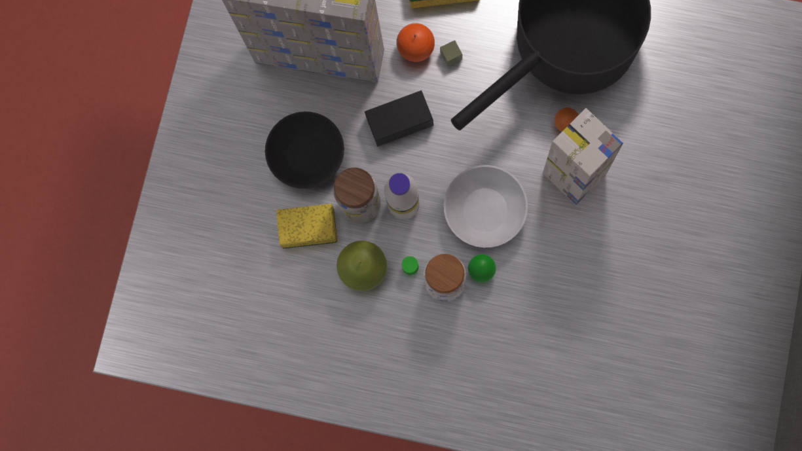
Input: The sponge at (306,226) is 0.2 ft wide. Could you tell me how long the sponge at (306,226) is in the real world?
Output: 0.3 ft
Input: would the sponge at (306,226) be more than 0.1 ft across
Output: yes
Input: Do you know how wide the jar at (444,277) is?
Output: 0.2 ft
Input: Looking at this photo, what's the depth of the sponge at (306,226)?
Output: 6.5 ft
